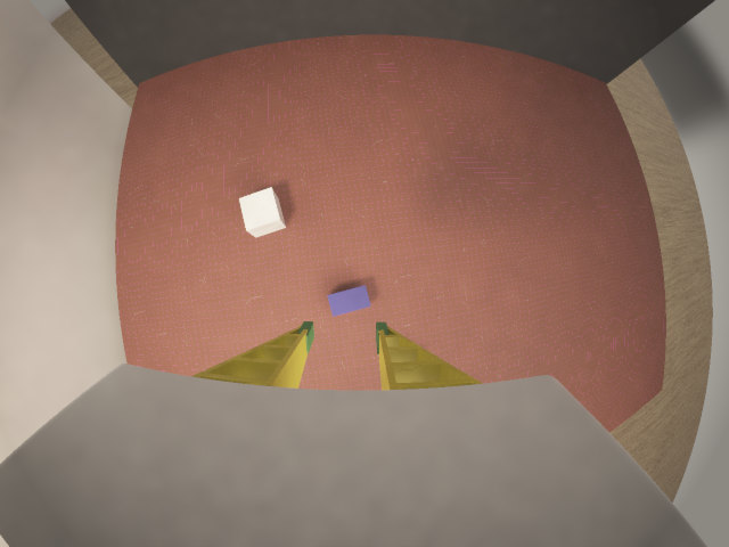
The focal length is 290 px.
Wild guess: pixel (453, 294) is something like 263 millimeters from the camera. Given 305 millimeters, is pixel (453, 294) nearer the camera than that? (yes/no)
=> No
